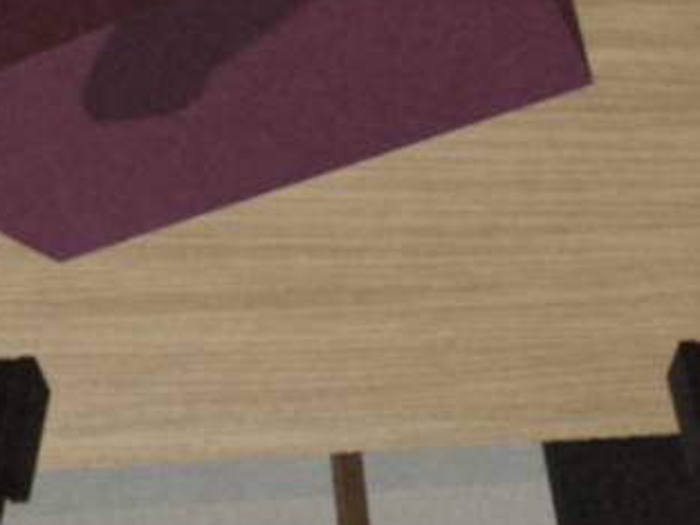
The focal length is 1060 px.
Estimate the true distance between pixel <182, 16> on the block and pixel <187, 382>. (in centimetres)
29.3
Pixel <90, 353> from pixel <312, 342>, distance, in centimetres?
7.5
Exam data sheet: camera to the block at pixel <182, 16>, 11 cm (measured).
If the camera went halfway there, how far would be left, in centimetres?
5.5
